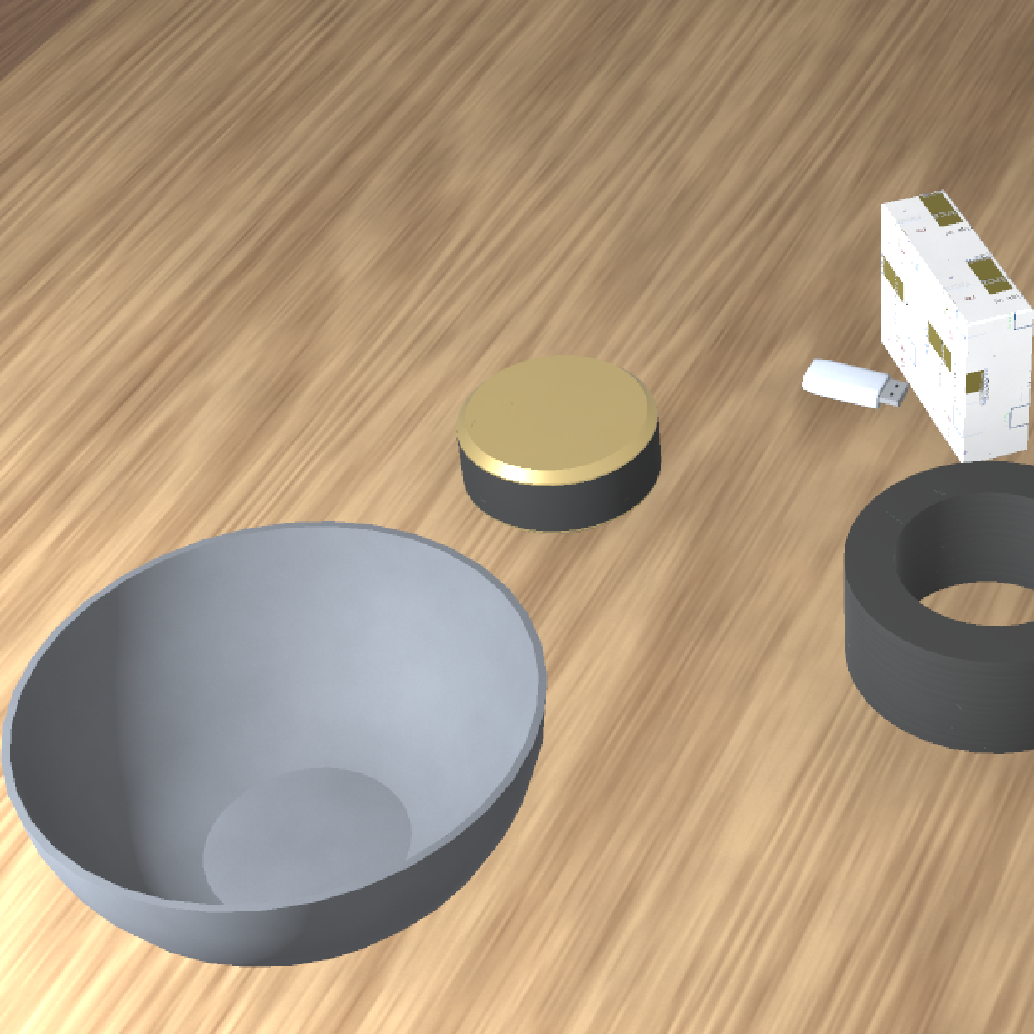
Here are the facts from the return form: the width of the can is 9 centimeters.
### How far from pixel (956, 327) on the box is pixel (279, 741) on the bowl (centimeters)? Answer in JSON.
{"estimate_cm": 35}

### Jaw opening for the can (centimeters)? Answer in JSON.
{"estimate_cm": 9}

